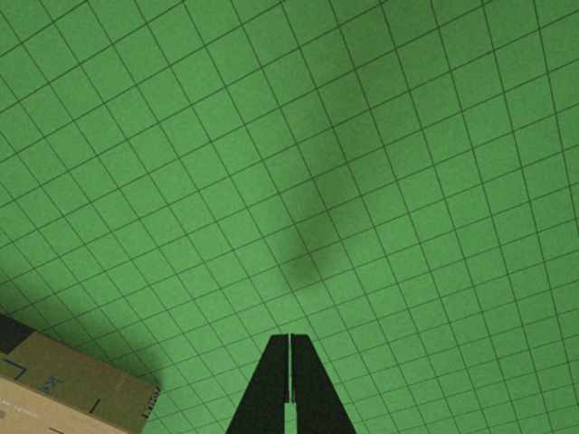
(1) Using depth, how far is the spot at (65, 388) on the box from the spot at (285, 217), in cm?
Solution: 13cm or so.
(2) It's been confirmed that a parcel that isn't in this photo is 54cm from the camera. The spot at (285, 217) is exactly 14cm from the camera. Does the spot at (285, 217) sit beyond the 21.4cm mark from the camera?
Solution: No
